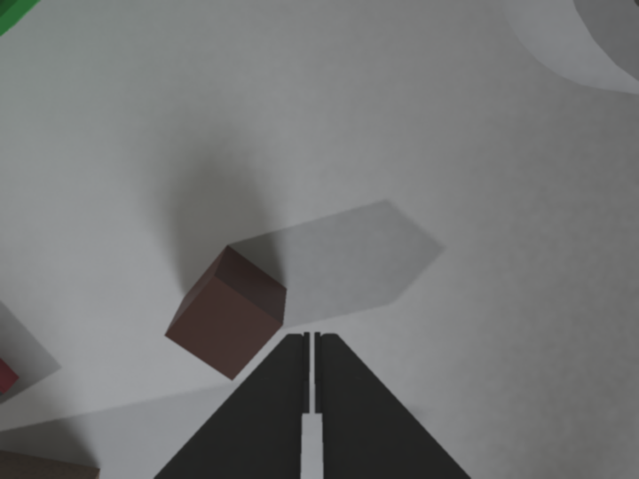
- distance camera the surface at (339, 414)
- 8.6 cm
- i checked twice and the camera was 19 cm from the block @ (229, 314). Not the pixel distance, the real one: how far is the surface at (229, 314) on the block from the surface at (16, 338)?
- 10.6 cm
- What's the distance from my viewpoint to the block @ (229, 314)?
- 19 cm
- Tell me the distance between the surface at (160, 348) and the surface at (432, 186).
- 13.5 cm
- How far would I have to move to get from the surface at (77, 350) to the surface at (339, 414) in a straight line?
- 17.5 cm
